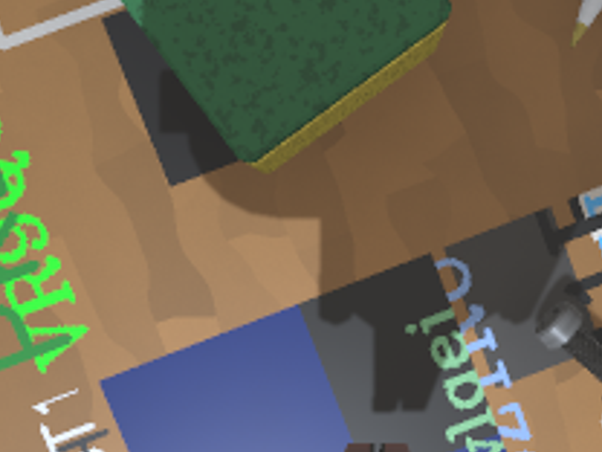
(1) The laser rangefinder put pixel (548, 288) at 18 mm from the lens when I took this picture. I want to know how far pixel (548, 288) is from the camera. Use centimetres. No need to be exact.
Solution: It looks closer to 18 centimetres, so I'd double-check that 18 mm.
